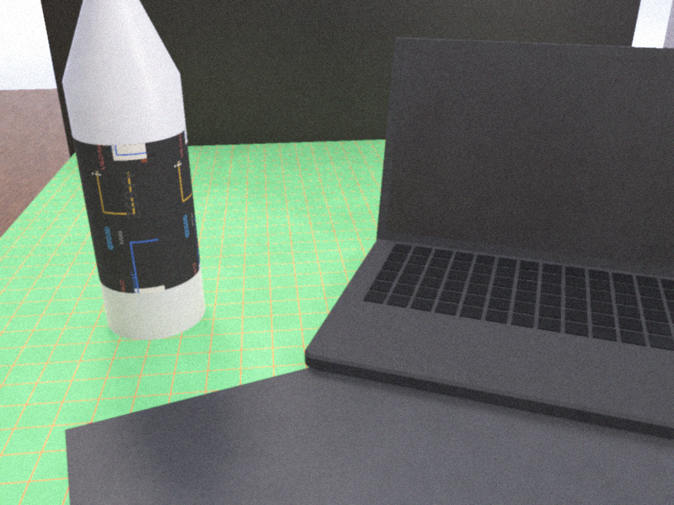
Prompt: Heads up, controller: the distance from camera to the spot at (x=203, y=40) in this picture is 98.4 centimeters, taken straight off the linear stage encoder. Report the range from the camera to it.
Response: 98.4 centimeters

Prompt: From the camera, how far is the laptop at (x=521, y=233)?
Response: approx. 63.8 centimeters

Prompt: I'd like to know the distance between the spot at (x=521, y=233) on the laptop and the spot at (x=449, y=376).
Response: approx. 22.9 centimeters

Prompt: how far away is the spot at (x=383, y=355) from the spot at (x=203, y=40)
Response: approx. 68.5 centimeters

